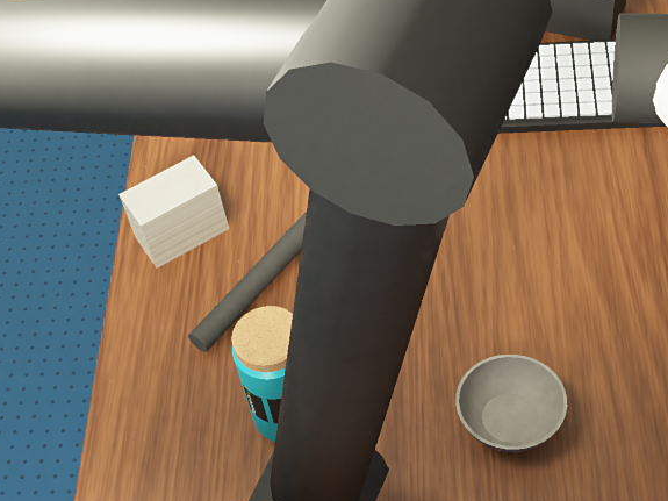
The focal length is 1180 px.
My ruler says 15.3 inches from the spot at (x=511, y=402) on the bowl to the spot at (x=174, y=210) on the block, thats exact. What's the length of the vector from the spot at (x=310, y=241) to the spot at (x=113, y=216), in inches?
67.5 inches.
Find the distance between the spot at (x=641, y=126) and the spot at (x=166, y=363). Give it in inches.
22.4 inches.
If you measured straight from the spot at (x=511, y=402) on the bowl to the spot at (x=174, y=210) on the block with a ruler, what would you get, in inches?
15.3 inches.
